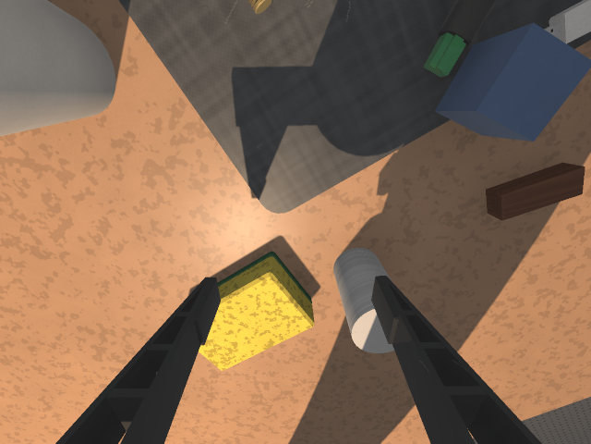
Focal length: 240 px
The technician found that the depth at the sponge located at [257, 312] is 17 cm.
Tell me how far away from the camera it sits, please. 17 cm.
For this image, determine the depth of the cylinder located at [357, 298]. 14.2 cm.
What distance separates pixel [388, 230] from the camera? 18 cm.
